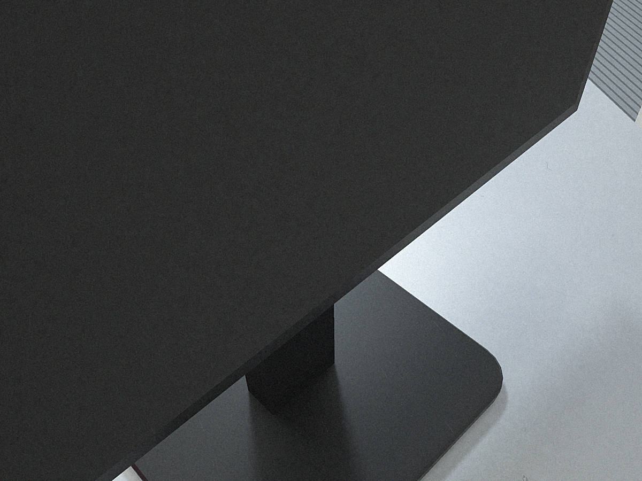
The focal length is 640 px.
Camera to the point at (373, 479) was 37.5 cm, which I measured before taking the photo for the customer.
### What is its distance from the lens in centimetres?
37.5 cm from the camera.

